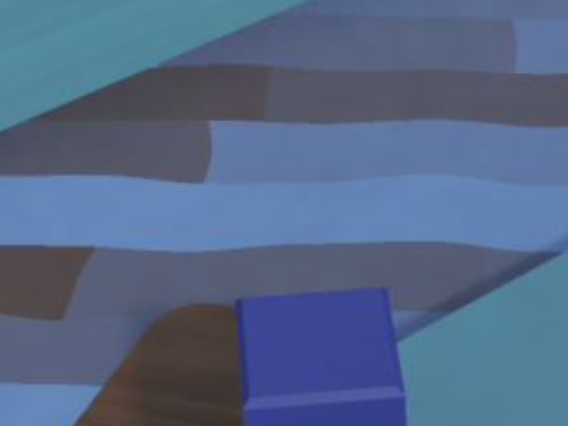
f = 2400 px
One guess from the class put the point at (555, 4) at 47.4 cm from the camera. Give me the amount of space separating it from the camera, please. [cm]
64.9 cm
